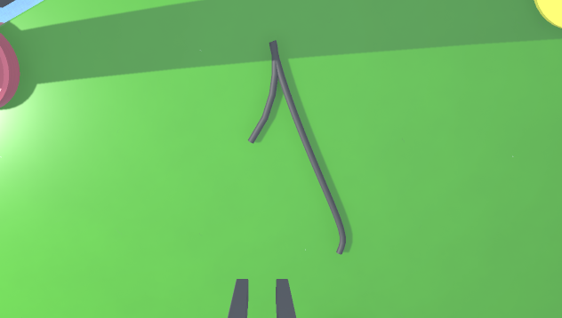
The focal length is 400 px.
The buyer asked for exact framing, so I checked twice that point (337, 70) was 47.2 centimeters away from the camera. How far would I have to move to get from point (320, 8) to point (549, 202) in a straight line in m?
0.382 meters
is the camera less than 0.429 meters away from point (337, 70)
No
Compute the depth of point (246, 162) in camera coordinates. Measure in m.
0.497 meters
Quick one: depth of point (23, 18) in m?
0.449 meters
